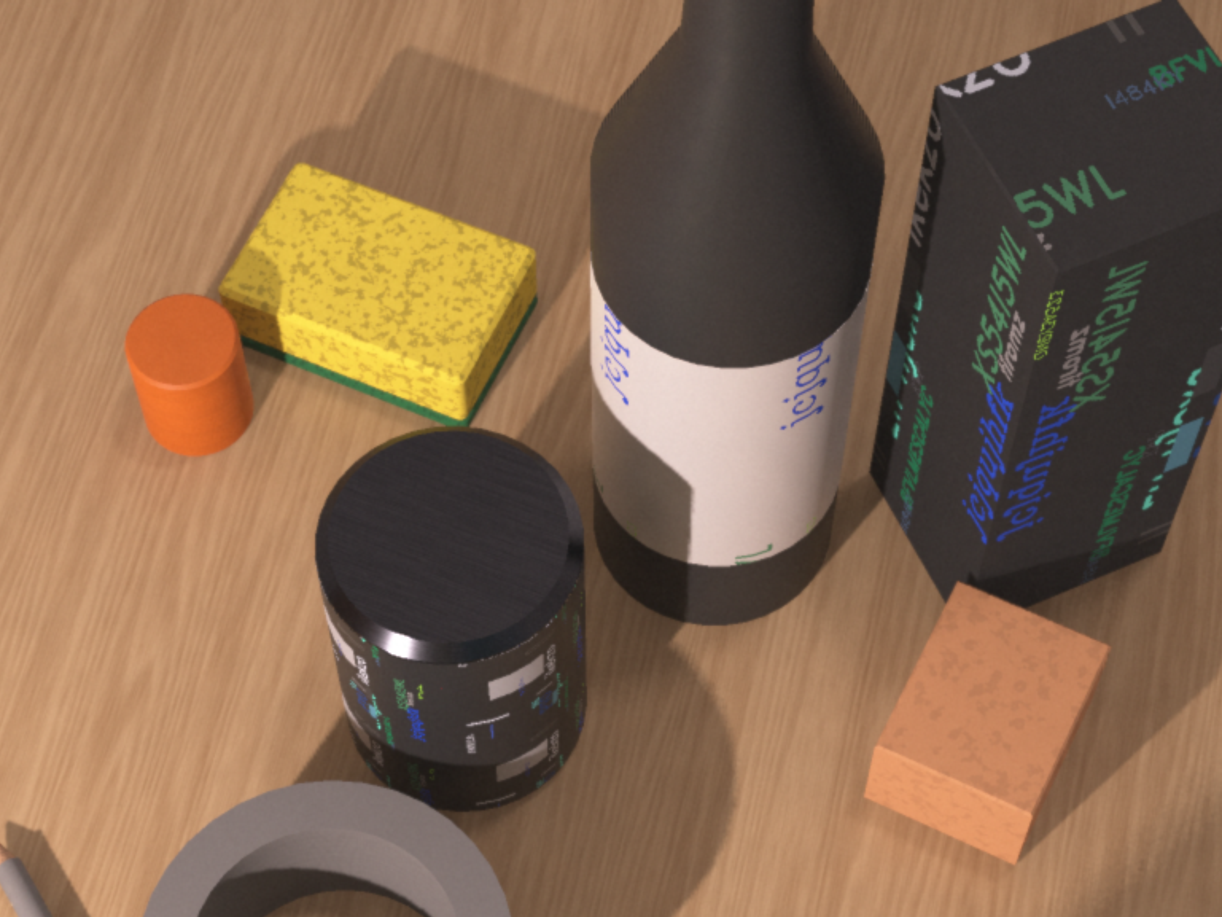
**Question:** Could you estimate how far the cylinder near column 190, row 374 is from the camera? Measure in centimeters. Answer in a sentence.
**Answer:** The camera is 83.9 cm from the cylinder near column 190, row 374.

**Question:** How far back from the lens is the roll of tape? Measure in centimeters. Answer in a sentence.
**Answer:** Its depth is about 77.9 cm.

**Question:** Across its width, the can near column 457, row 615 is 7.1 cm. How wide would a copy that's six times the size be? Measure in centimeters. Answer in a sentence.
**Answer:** It works out to 42.6 cm.

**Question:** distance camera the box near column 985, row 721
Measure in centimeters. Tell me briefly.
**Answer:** 77.6 cm.

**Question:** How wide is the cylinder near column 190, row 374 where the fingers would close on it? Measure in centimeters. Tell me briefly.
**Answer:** 3.5 cm

